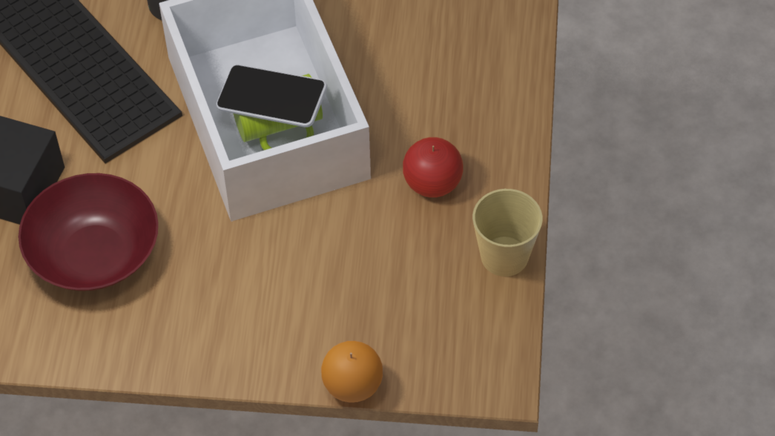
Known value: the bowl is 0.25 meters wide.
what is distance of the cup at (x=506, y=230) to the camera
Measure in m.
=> 3.45
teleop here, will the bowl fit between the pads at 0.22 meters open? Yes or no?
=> no
